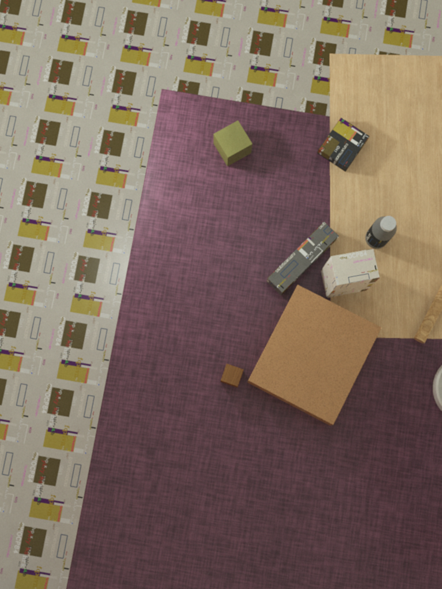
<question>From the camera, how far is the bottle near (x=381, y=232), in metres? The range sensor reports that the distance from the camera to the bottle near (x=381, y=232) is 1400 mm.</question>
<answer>1.4 metres</answer>
